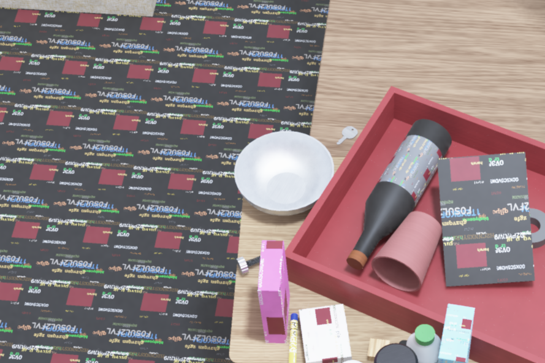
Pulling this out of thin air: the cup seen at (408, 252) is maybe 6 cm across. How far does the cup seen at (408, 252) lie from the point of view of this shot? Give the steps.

Actual size ~ 7.7 cm
Edges: (391, 236), (428, 265)
Apparent size = sqrt((428 - 391)**2 + (265 - 236)**2) = 47 px
Focal length ~ 1240 px
Depth = focal length * actual size / apparent size = 1240 * 7.7 / 47 = 203.1 cm
